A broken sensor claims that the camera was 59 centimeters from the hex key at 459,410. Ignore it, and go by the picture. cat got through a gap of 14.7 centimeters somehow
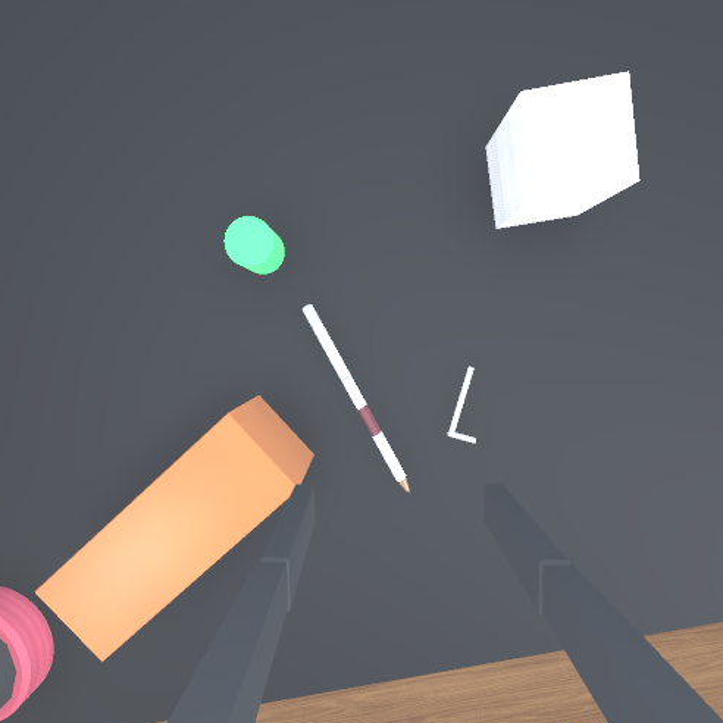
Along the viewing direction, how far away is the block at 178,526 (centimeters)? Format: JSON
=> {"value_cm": 18.6}
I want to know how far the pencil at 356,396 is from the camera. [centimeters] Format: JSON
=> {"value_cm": 22.3}
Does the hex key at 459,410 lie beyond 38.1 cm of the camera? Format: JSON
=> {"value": false}
